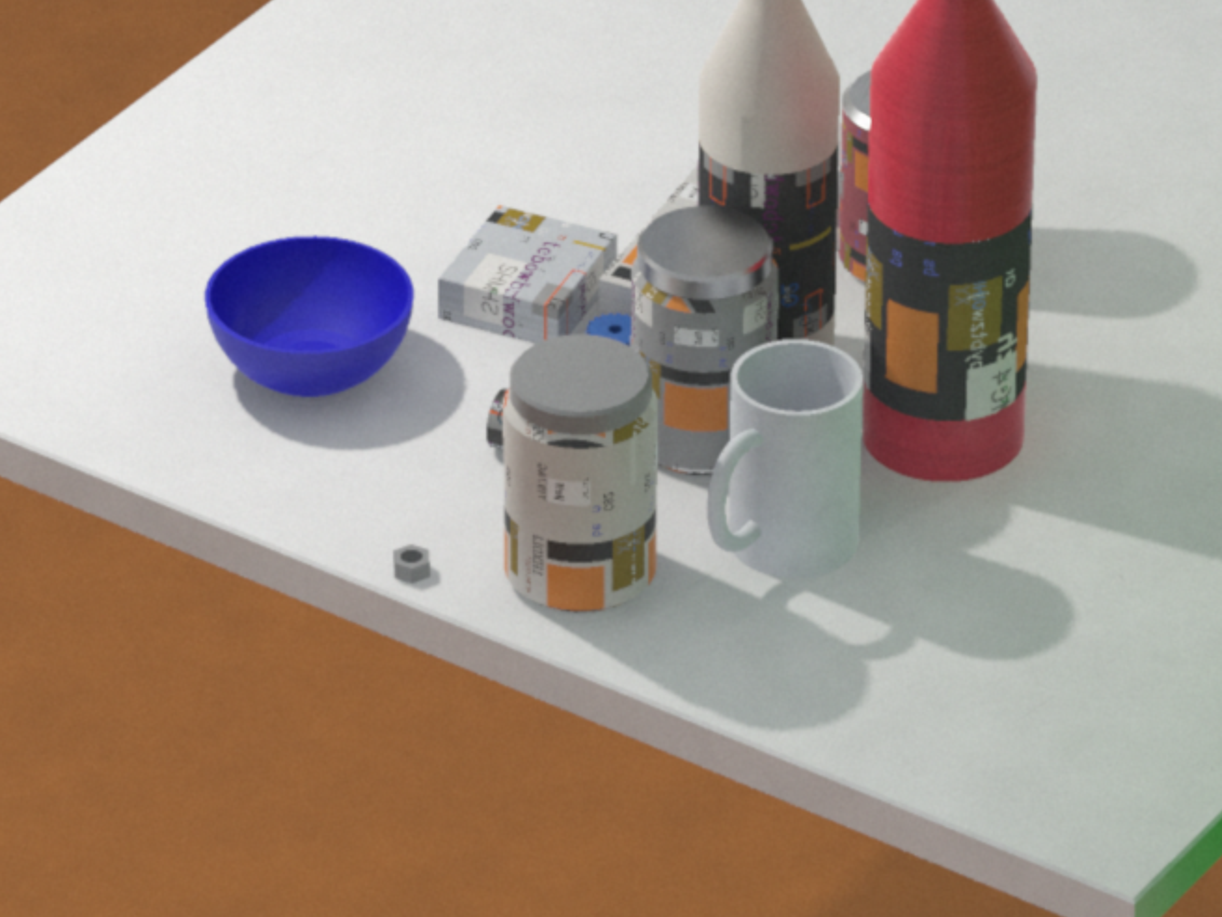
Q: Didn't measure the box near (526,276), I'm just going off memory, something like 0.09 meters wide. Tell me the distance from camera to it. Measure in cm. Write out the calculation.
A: True span ≈ 8.1 cm
Edge pixels: (455, 258), (596, 293)
Span in pixels = √((596 - 455)² + (293 - 258)²) = 145 px
Focal length ≈ 8410 px
Depth = focal length · true span / span in pixels = 8410 · 8.1 / 145 = 469.8 cm
